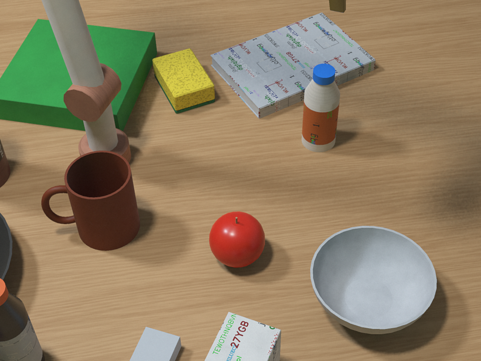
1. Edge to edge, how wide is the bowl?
147 mm
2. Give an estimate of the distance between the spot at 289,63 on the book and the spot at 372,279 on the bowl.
415 mm
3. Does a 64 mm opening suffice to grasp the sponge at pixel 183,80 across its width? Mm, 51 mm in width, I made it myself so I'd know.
yep
